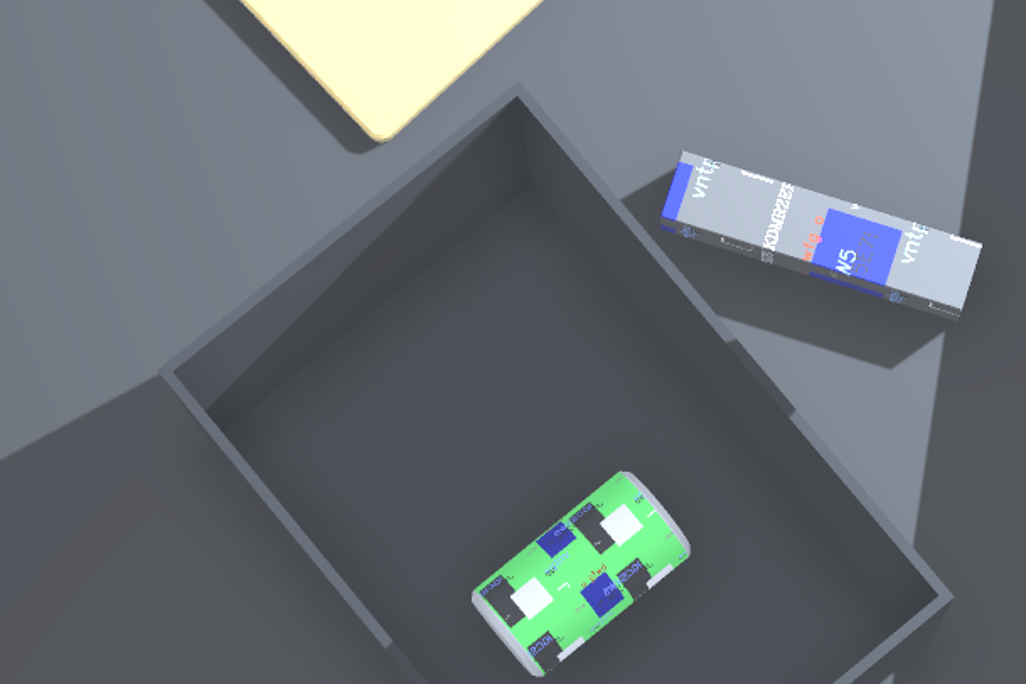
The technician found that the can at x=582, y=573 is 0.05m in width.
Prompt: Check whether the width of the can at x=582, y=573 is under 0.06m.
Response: yes

